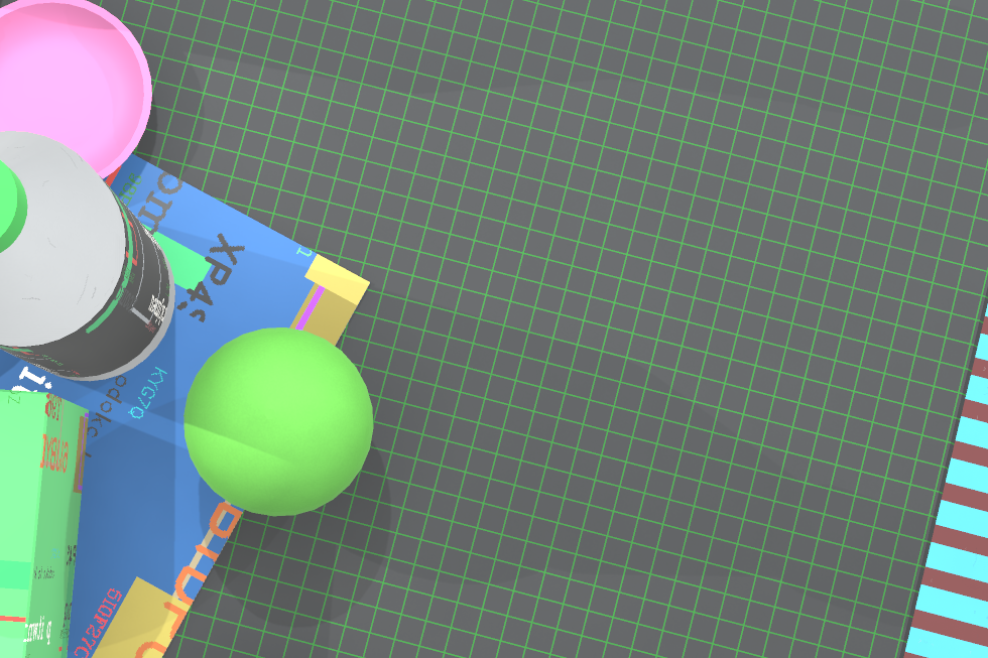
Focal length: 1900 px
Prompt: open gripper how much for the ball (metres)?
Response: Maybe 0.065 m.

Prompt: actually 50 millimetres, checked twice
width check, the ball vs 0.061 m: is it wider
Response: no

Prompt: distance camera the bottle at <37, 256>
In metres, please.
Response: The depth is 0.426 m.

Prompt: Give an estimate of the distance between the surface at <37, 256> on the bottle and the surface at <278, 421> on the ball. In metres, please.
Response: It comes to 0.09 m.

